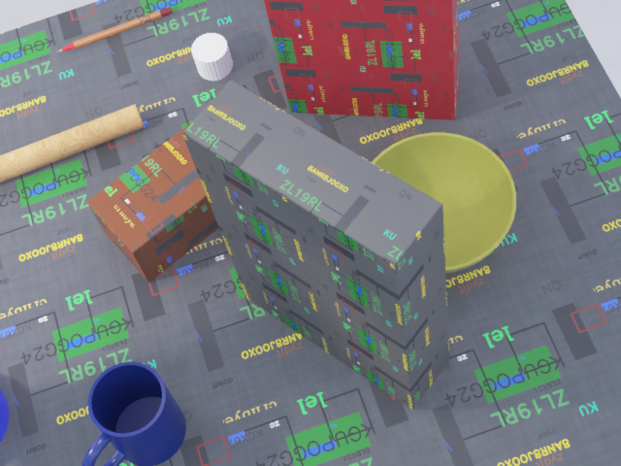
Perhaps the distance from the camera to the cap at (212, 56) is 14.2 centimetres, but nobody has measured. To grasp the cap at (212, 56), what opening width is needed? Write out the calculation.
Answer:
Depth ≈ 120.1 cm
Opposite edges: (195, 62), (228, 51)
Size in pixels = √((228 - 195)² + (62 - 51)²) = 35 px
Focal length ≈ 1200 px
Real size = depth · size in pixels / focal length = 120.1 · 35 / 1200 = 3.5 cm
